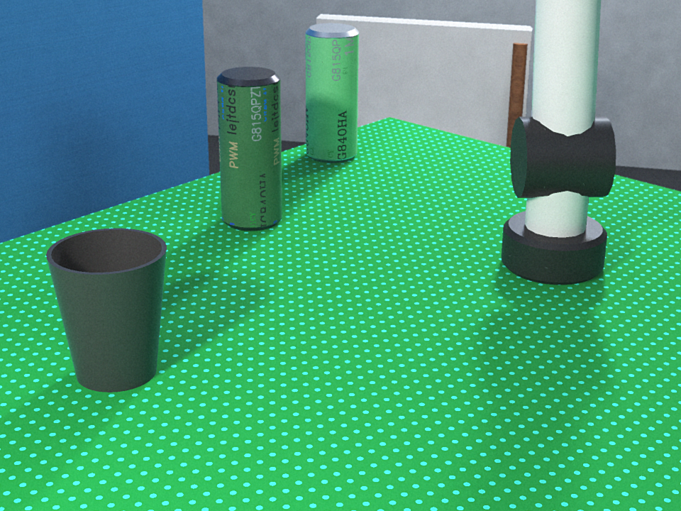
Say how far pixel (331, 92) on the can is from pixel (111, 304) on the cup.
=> It comes to 479mm.
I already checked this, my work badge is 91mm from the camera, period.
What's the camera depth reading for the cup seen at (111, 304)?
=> About 688mm.
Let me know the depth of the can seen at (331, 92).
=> Its depth is about 1107mm.
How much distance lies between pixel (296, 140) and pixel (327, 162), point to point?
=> Around 3100mm.
